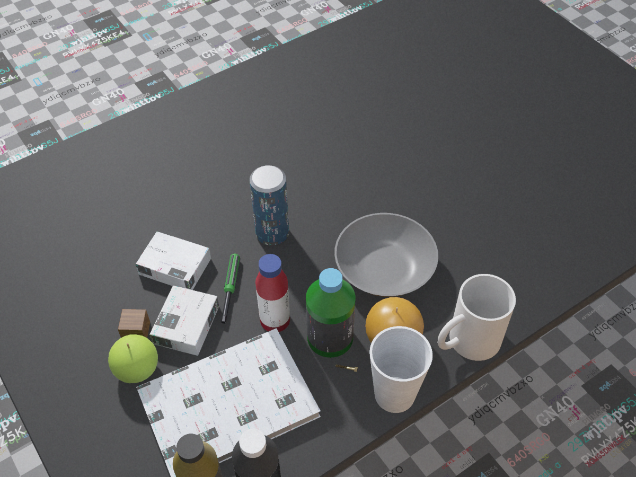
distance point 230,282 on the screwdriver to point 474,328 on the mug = 365 mm.
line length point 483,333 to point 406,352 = 106 mm.
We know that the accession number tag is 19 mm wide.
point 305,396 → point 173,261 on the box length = 294 mm.
